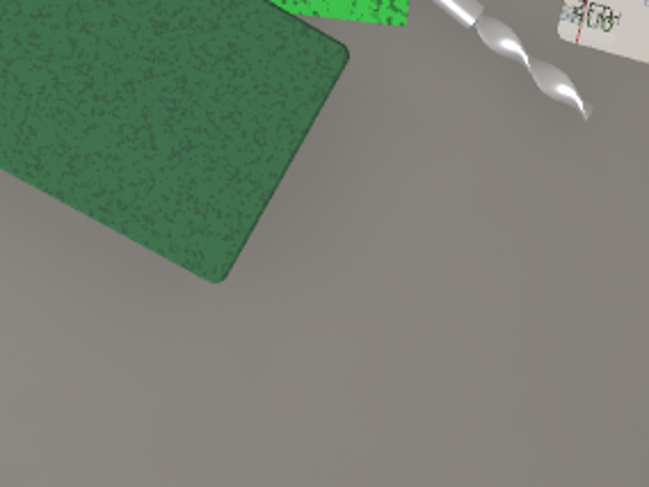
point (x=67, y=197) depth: 31.9 cm.
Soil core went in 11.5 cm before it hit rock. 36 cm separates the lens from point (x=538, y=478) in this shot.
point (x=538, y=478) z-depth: 36 cm.
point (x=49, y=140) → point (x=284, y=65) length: 6.3 cm.
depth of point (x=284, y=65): 31.8 cm.
